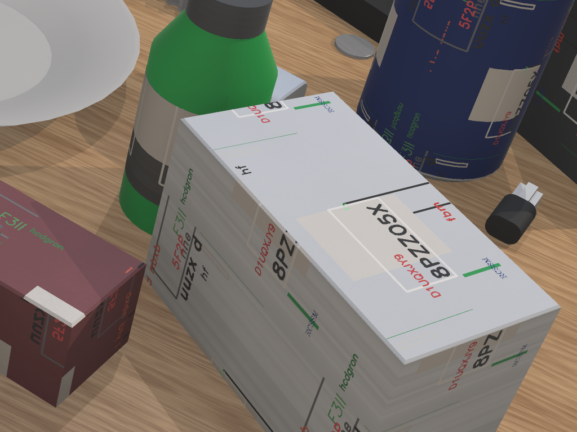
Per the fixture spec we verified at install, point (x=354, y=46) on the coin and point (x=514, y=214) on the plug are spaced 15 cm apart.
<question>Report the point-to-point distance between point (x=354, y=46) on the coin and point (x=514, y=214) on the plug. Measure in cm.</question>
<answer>15</answer>
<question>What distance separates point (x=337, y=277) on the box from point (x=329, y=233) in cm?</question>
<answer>2.1</answer>
